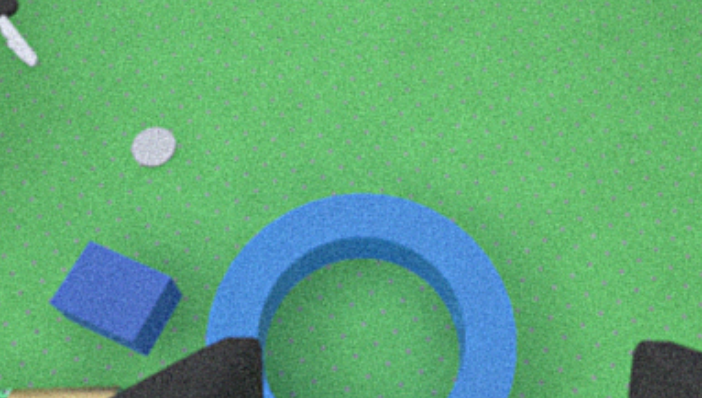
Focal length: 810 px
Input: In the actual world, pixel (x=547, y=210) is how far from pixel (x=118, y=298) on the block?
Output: About 17.6 centimetres apart.
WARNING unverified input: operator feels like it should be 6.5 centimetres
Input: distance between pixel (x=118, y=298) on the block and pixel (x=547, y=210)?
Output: About 17.6 centimetres, straight-line.
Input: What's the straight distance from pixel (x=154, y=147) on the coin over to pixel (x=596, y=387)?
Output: Just about 20.8 centimetres.
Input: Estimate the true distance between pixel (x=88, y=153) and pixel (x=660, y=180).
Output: About 25 centimetres.
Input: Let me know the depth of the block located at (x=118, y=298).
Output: The camera is 30.6 centimetres from the block located at (x=118, y=298).
